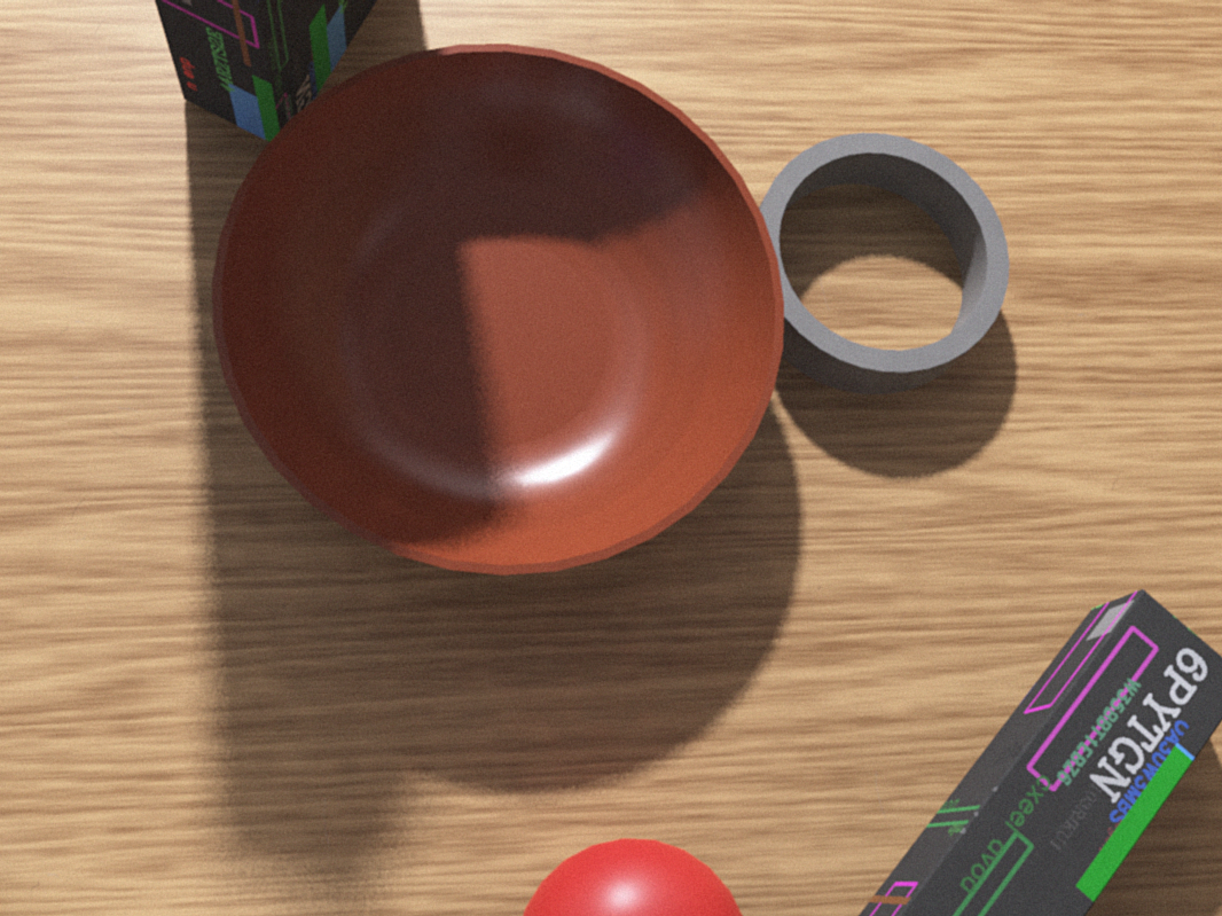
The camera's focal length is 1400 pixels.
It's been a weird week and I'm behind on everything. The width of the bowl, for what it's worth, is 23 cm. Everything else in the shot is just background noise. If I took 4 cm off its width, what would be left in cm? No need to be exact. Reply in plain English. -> Going by the figure you gave, it's 19 cm.
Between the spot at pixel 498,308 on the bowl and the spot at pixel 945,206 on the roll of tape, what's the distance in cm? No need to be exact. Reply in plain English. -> 21 cm
